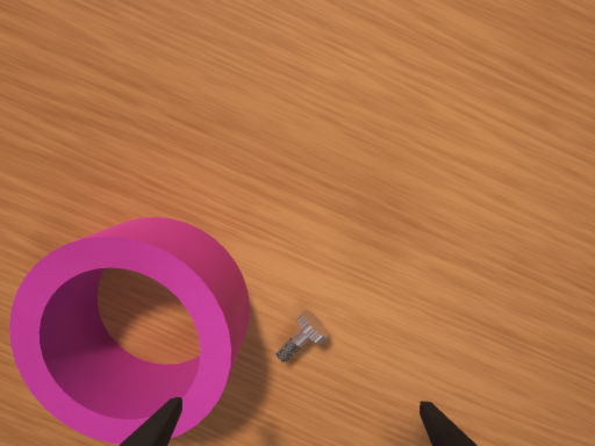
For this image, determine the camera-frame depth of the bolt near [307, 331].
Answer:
20.4 cm
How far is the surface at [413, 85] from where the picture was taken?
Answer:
19.5 cm
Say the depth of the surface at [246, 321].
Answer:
21.6 cm
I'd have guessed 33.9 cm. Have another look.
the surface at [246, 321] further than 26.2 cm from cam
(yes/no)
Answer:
No
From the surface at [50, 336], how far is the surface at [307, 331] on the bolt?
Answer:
12.6 cm
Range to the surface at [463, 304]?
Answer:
21.5 cm
